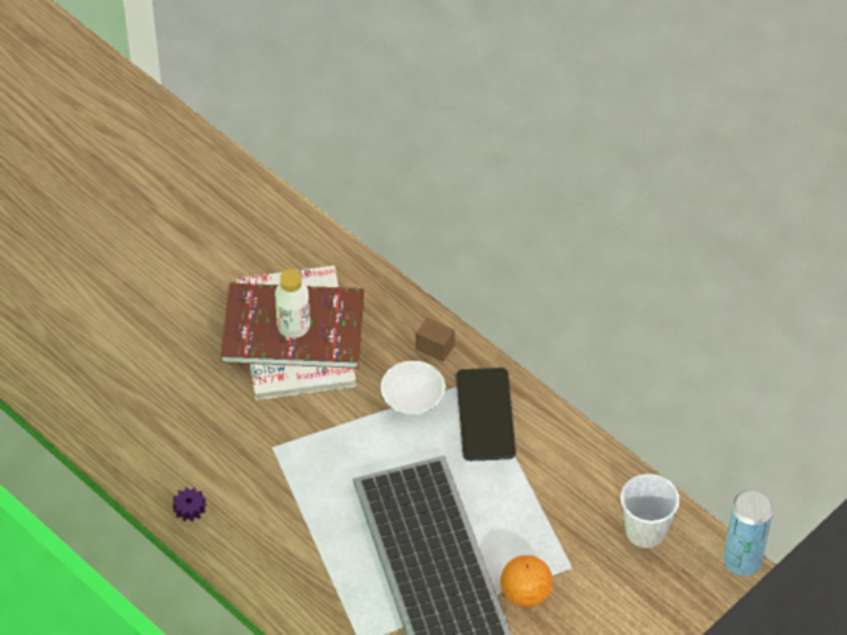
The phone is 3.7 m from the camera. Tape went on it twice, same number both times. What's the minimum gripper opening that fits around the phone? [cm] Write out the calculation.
Distance from the camera ≈ 370.0 cm (your figure)
Opposite edges: (459, 416), (511, 412)
Span in pixels = √((511 - 459)² + (416 - 412)²) = 52 px
Focal length ≈ 2660 px
Actual span = distance from the camera × span in pixels / focal length = 370.0 × 52 / 2660 = 7.2 cm
